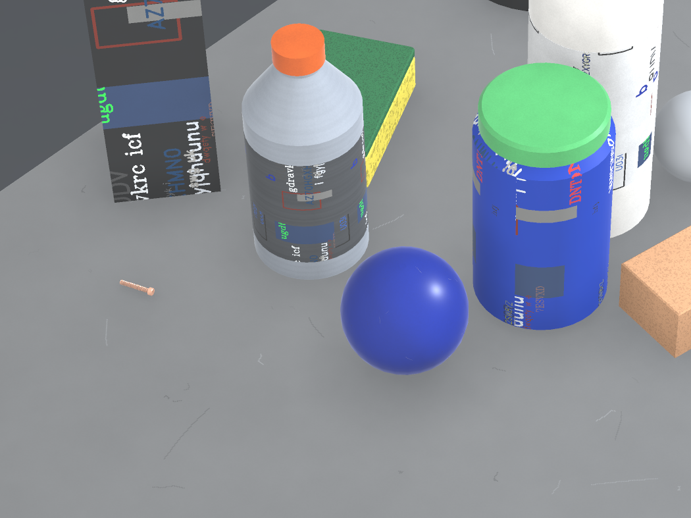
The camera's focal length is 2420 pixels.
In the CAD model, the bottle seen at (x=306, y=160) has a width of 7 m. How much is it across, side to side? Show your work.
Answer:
7 m can't be right, so I'll go by the picture.
Depth ~ 139.5 cm
Edges: (246, 155), (364, 148)
Size in pixels = sqrt((364 - 246)**2 + (155 - 148)**2) = 118 px
Real size = depth * size in pixels / focal length = 139.5 * 118 / 2420 = 6.8 cm
